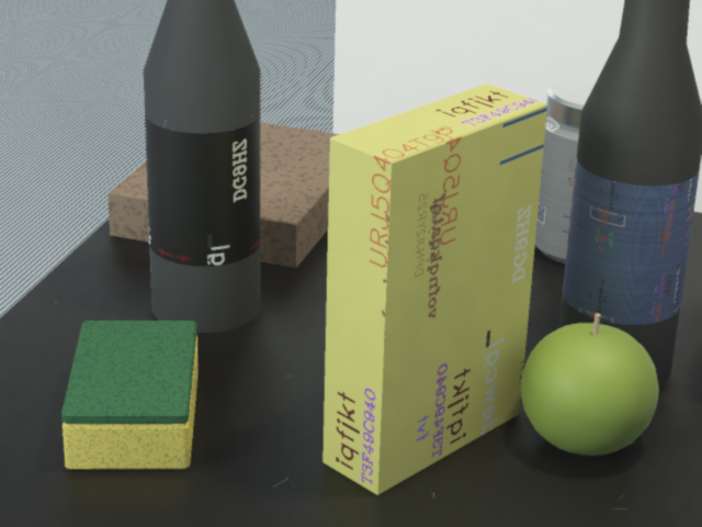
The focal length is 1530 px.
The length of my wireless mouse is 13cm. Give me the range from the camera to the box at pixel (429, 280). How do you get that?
Actual size: about 17.0 cm
Endpoints: (424, 467), (439, 100)
Size in pixels = sqrt((439 - 424)^2 + (467 - 100)^2) = 367 px
Distance from the camera = focal length * actual size / size in pixels = 1530 * 17.0 / 367 = 70.9 cm
